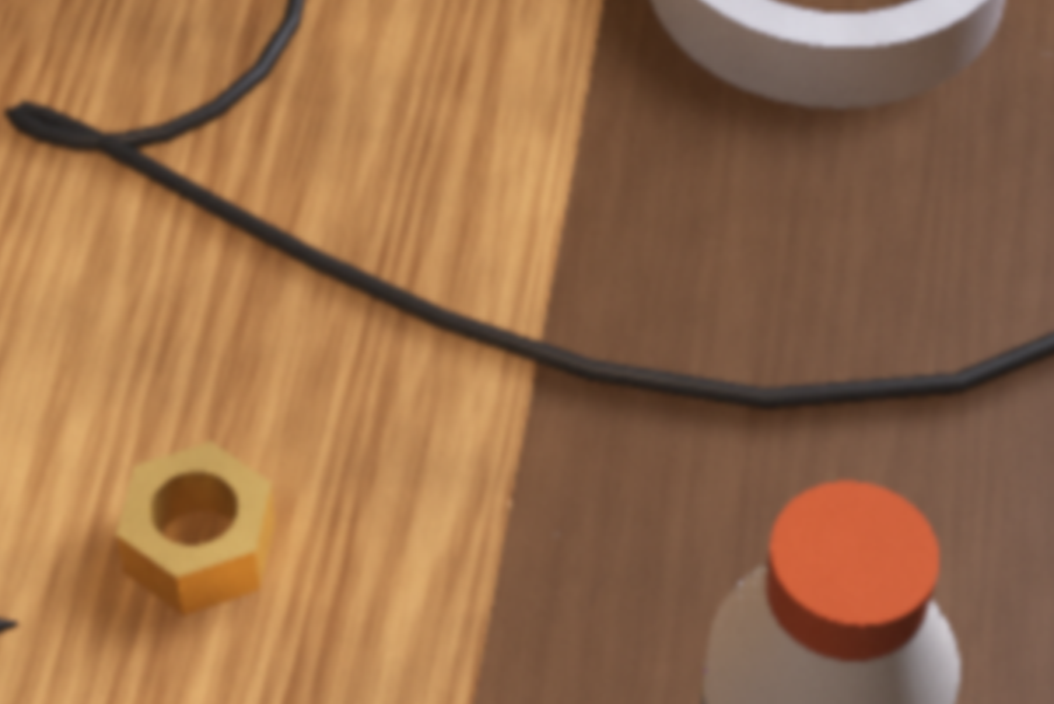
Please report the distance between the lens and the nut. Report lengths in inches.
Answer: 24.8 inches
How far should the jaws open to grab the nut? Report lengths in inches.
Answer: 1.4 inches
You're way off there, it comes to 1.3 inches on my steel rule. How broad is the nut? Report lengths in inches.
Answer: 1.3 inches
